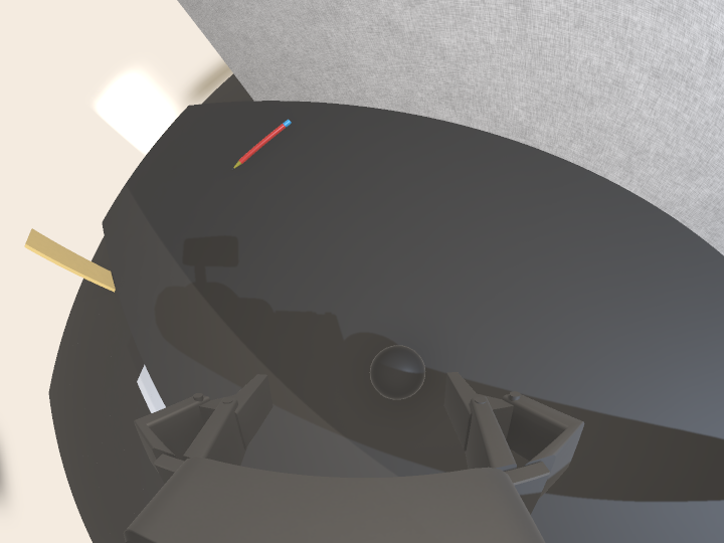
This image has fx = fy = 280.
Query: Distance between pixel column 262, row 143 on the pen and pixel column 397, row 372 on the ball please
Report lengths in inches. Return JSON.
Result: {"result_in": 16.4}
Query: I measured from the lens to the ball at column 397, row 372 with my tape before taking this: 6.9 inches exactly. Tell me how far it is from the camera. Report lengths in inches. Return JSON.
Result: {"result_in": 6.9}
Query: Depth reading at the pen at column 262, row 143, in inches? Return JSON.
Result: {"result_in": 15.6}
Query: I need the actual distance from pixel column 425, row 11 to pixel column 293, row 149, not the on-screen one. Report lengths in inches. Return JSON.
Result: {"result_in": 13.2}
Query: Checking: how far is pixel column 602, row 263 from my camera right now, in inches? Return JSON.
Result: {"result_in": 7.2}
